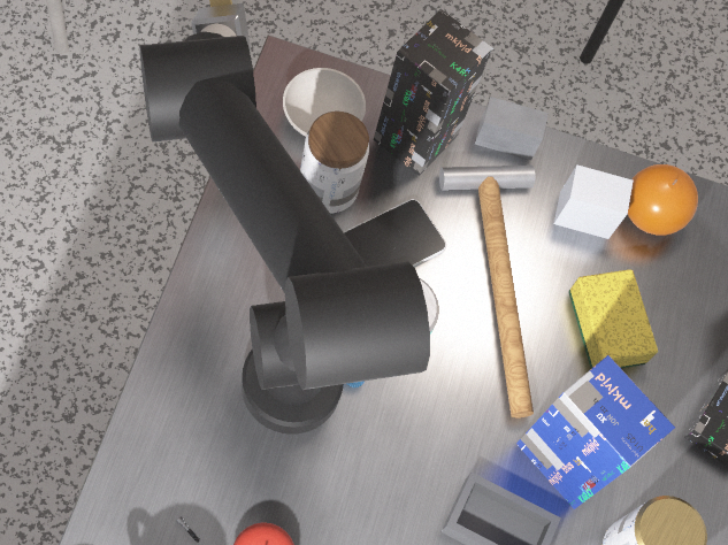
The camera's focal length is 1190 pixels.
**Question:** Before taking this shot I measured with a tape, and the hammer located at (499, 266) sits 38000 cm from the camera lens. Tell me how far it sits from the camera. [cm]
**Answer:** Roughly 136 cm. The 38000 cm figure must have the wrong number or unit.

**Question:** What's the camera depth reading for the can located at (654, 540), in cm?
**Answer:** 117 cm

